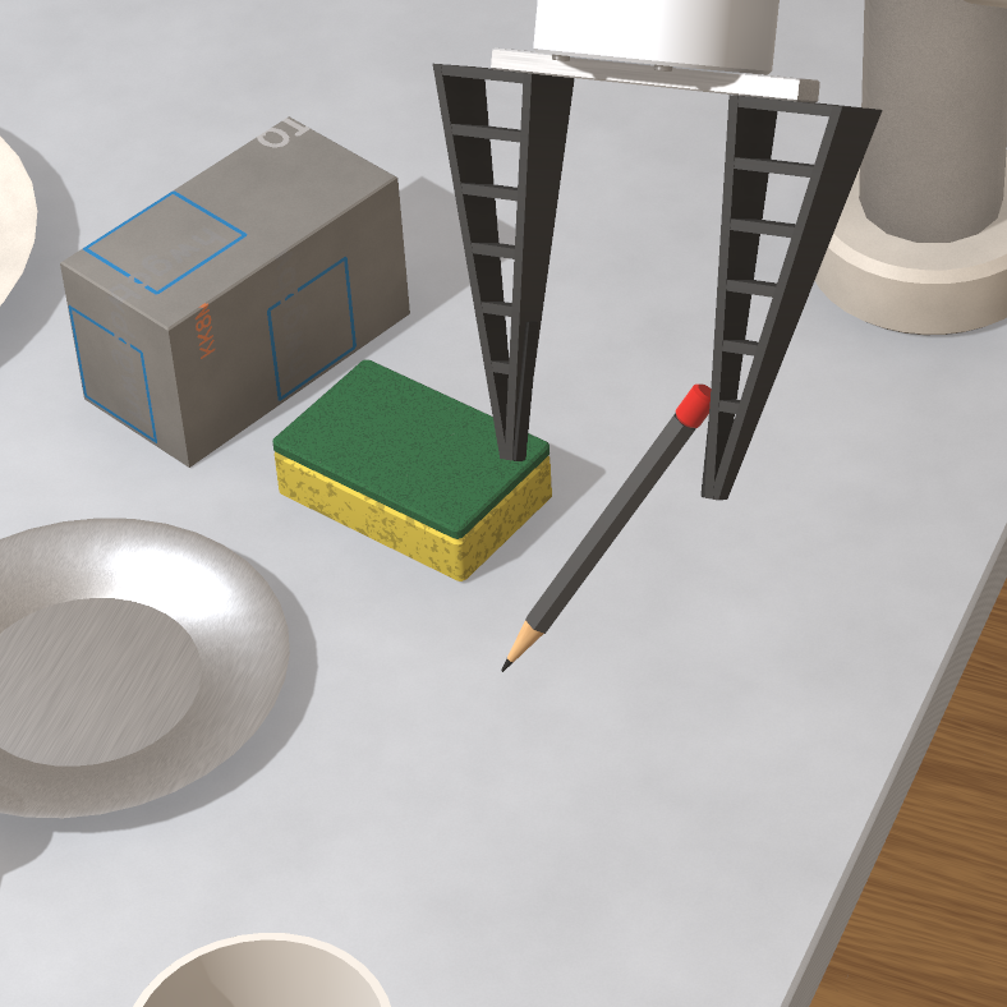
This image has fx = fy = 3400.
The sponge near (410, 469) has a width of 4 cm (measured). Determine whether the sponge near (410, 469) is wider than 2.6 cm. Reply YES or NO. YES
